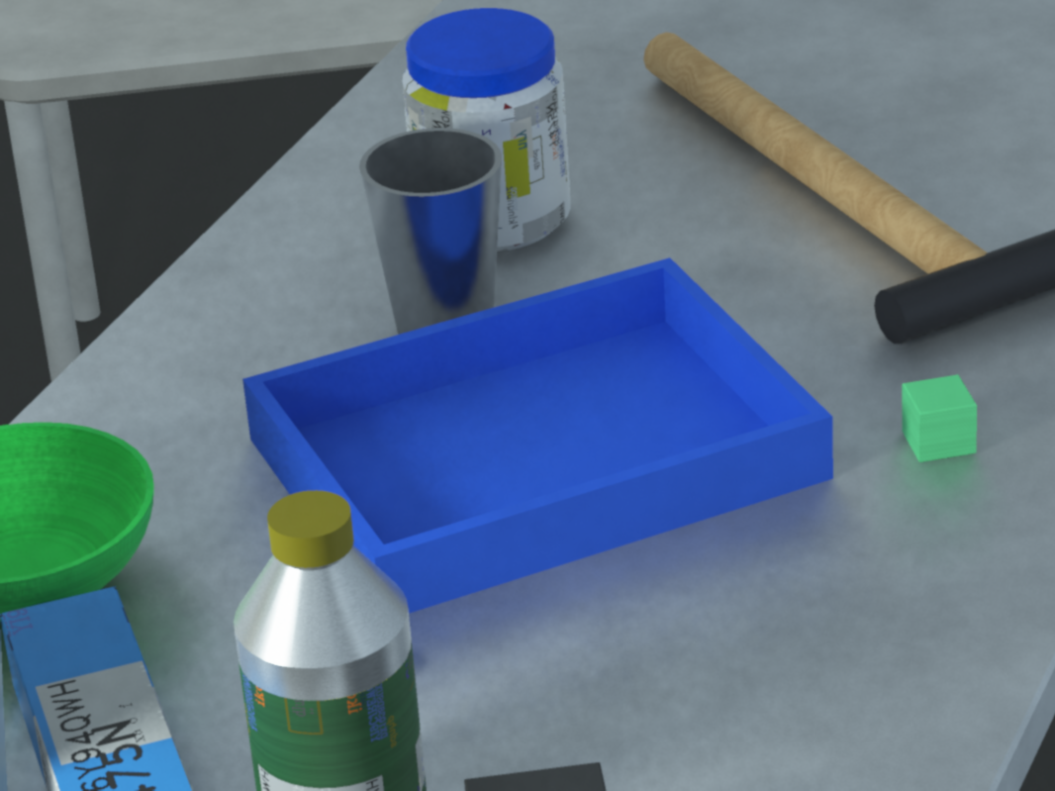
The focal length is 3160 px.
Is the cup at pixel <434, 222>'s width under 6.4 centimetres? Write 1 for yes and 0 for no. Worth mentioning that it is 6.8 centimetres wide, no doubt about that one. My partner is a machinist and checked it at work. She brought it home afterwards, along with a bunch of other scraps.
0
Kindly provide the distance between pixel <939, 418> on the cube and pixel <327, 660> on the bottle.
43.3 centimetres
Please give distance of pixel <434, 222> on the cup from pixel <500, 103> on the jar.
11.8 centimetres
